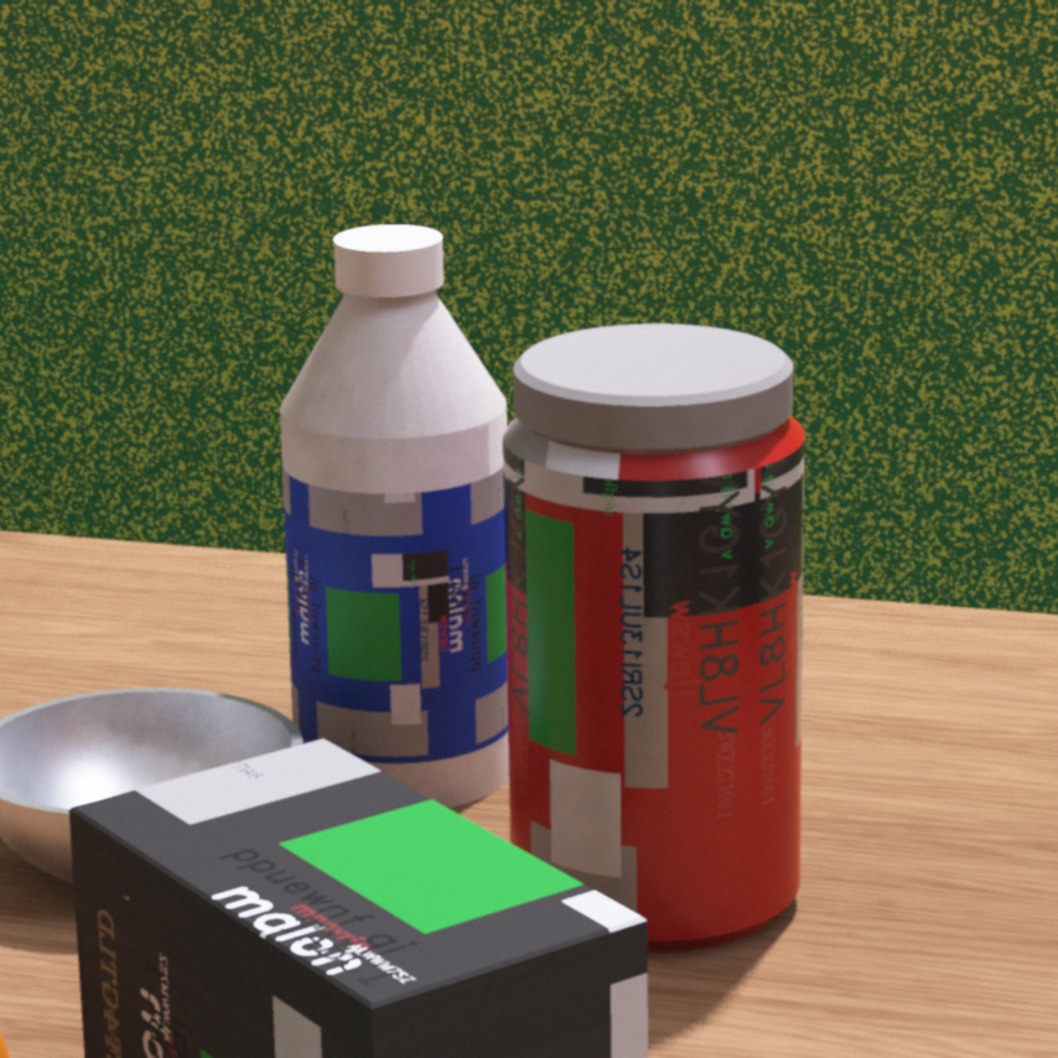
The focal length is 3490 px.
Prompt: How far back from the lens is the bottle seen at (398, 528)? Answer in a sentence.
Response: It's about 95.9 cm away.

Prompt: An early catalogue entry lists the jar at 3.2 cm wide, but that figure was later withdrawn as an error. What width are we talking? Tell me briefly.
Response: Probably around 7.5 cm.

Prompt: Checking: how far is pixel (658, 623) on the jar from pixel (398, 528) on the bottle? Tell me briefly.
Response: roughly 12 cm

